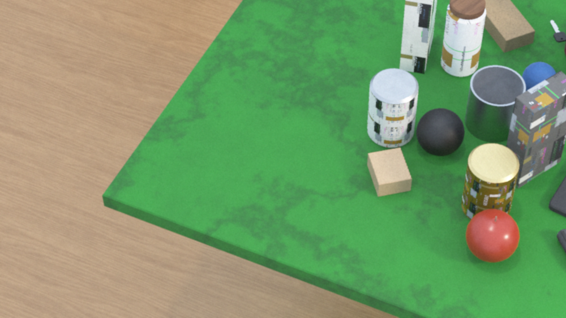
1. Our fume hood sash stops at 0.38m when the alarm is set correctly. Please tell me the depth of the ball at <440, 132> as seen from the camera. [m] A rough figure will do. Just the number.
1.9
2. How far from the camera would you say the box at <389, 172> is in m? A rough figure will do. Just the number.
1.9
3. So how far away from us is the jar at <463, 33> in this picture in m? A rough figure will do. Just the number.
2
